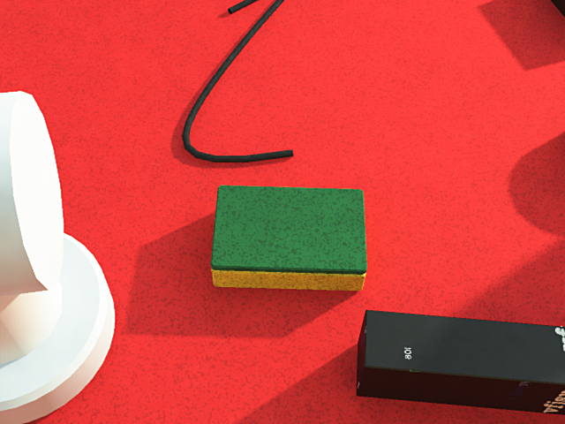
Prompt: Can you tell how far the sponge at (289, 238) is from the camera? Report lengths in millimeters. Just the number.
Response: 497

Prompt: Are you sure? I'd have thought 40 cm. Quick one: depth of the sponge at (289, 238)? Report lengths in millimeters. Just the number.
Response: 497

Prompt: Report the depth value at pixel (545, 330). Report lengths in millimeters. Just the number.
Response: 438

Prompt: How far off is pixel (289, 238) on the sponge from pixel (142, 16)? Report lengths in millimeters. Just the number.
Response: 295

